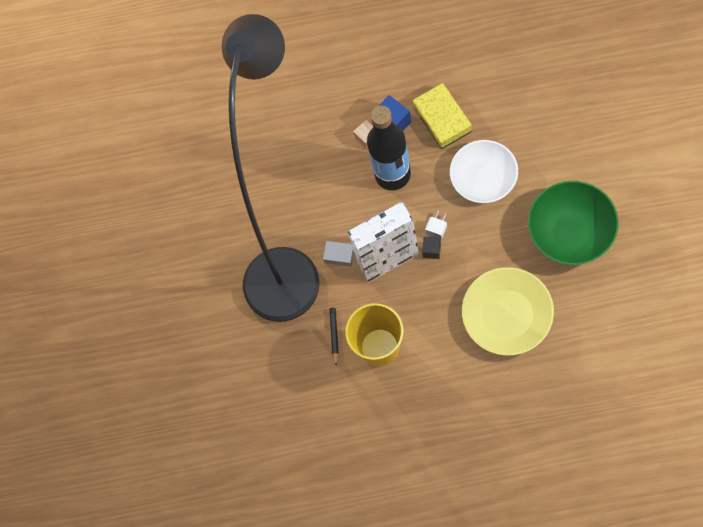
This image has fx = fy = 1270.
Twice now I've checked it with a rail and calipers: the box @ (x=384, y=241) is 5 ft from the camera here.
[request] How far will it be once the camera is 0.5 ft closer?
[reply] 4.5 ft
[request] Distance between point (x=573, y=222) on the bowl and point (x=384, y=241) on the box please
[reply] 0.9 ft
